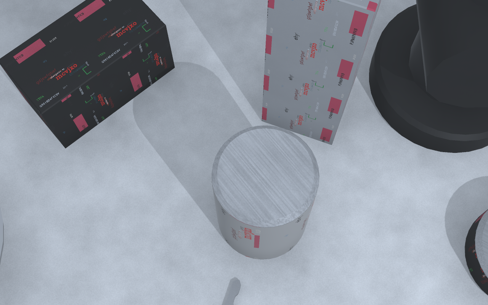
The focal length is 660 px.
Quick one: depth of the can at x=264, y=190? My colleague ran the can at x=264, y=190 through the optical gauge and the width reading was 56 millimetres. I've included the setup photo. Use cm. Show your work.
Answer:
Real size ≈ 5.6 cm (your figure)
Edge pixels: (211, 175), (312, 207)
Apparent size = √((312 - 211)² + (207 - 175)²) = 106 px
Depth = focal length · real size / apparent size = 660 · 5.6 / 106 = 34.9 cm
